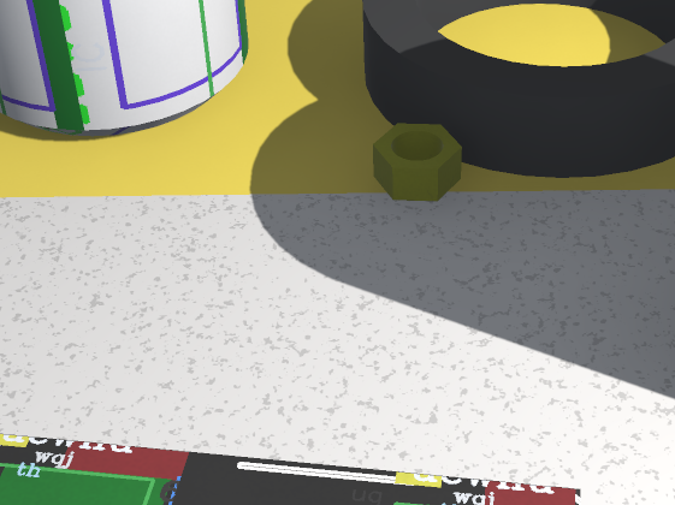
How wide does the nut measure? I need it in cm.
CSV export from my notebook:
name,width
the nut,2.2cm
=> 2.2
